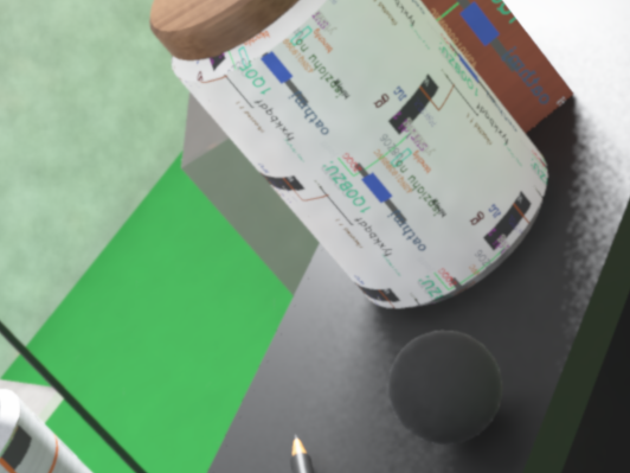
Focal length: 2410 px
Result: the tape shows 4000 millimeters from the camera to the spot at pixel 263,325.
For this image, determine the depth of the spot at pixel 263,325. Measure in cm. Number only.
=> 400
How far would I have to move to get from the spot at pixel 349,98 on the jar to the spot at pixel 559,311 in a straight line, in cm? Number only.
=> 10.9
